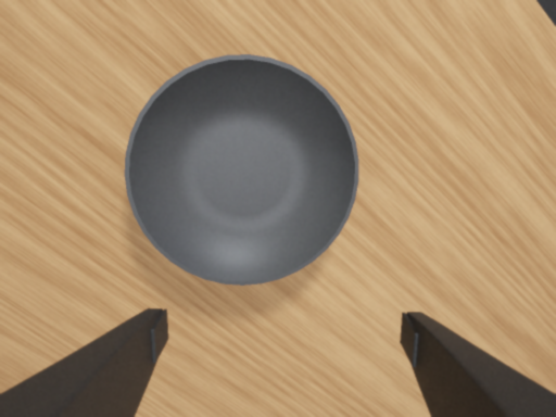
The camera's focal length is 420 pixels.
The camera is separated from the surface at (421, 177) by 33.5 cm.
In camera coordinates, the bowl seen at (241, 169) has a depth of 31.2 cm.
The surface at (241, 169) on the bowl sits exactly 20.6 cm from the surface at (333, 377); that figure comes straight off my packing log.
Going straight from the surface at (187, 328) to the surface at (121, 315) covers 5.4 cm.
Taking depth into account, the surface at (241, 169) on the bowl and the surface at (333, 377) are 20.6 cm apart.
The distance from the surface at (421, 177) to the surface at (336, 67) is 11.1 cm.
